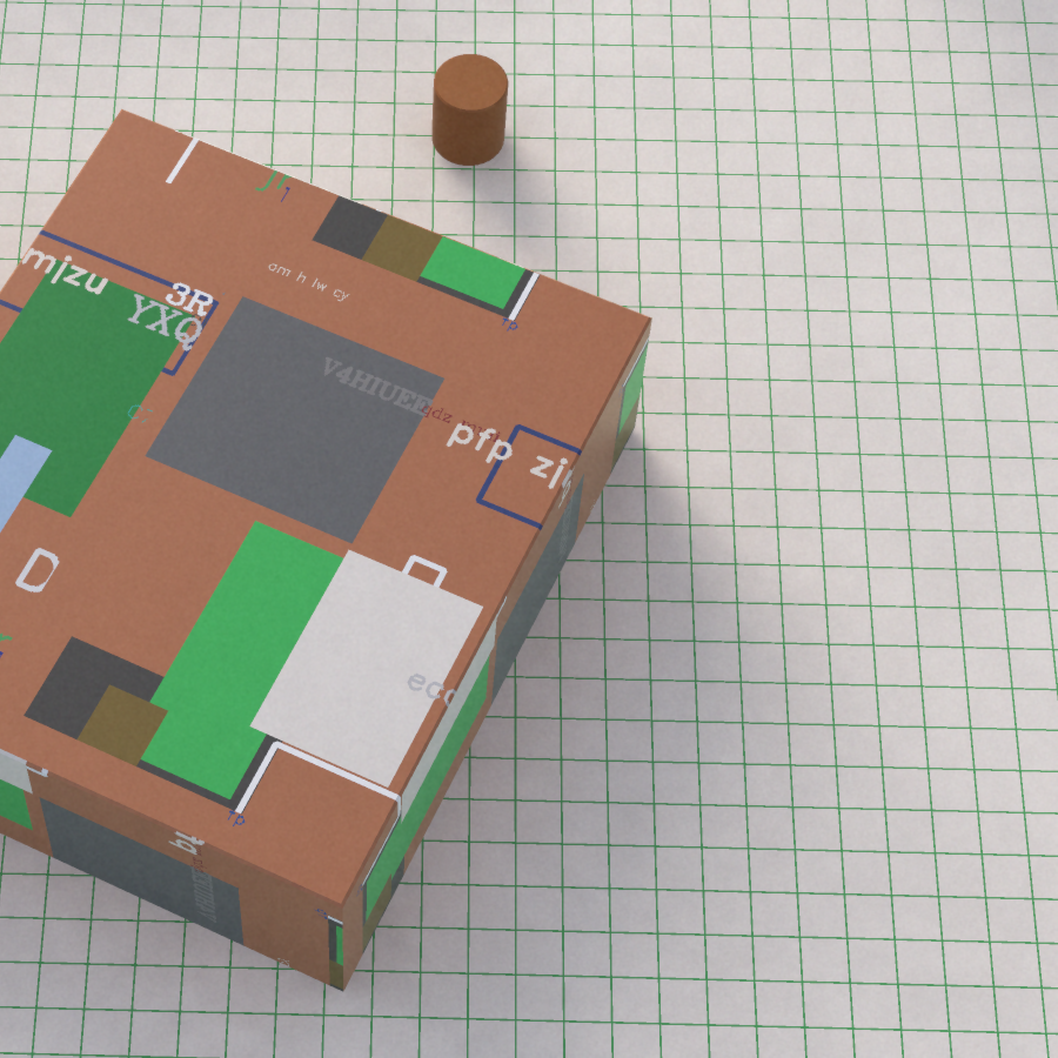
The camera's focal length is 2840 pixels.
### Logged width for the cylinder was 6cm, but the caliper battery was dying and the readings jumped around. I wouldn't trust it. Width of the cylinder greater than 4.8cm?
No

